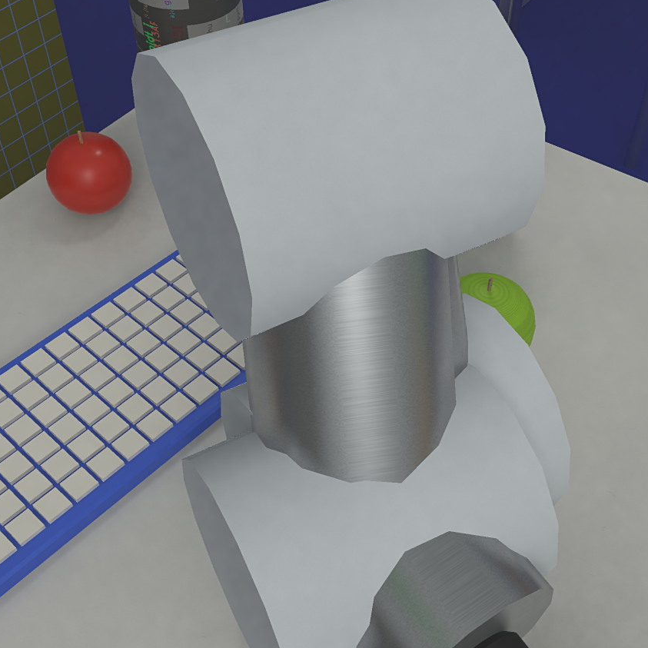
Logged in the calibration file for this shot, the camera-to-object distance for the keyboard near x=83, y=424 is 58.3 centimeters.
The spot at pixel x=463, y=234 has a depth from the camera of 33.9 centimeters.
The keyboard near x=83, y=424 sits 58.3 centimeters from the camera.
